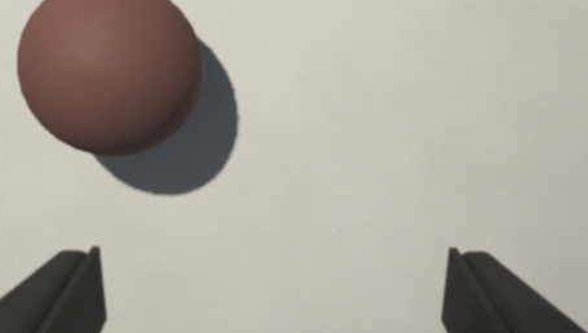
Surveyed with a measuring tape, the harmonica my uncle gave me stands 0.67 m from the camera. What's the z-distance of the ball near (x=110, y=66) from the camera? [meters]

0.178

